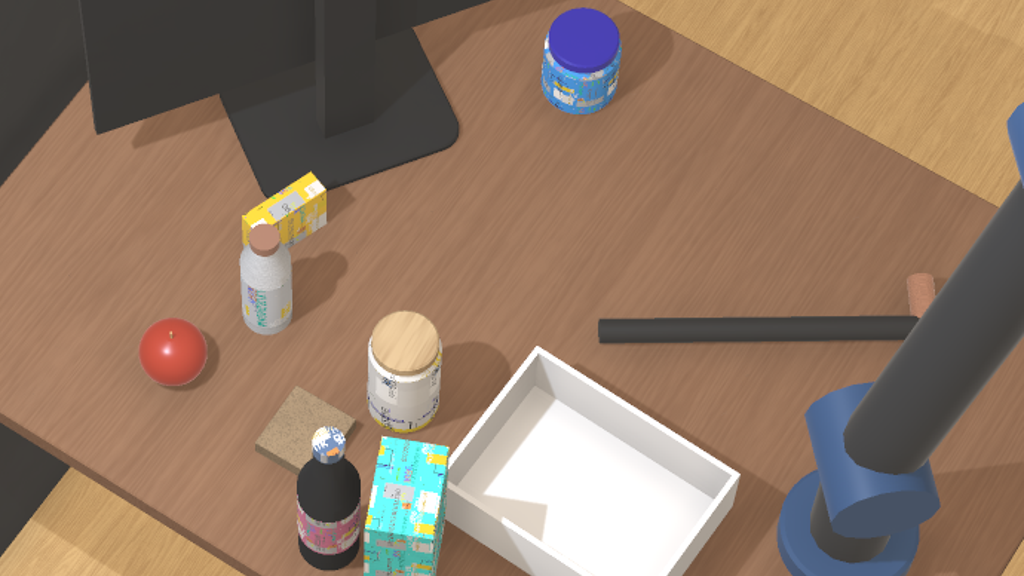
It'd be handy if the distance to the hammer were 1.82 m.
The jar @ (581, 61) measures 0.08 m across.
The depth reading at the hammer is 3.3 m.
